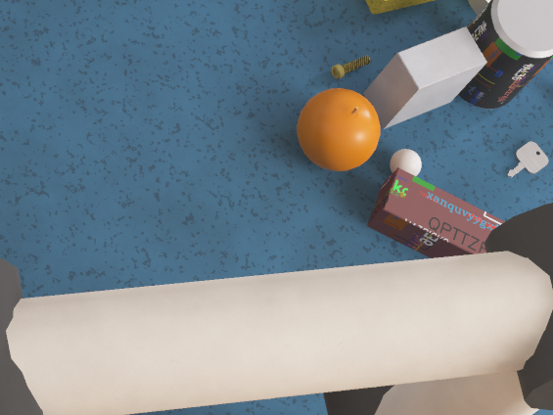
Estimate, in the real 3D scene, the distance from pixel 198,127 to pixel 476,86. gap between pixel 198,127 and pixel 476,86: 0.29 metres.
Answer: 0.29 metres
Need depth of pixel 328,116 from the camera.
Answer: around 2.14 metres
